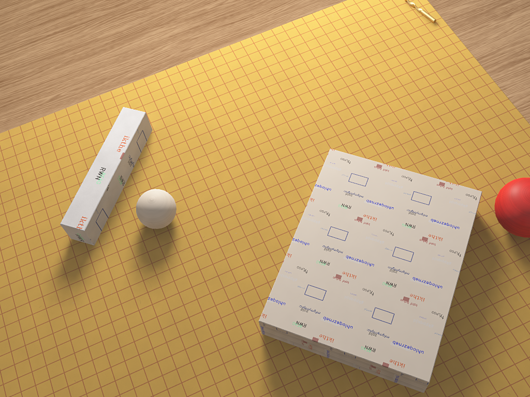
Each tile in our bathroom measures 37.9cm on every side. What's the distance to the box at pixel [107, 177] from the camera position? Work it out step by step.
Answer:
Actual size: about 5.3 cm
Endpoints: (91, 166), (125, 183)
Apparent size = sqrt((125 - 91)^2 + (183 - 166)^2) = 38 px
Focal length: about 660 px
Depth = focal length * actual size / apparent size = 660 * 5.3 / 38 = 92.1 cm
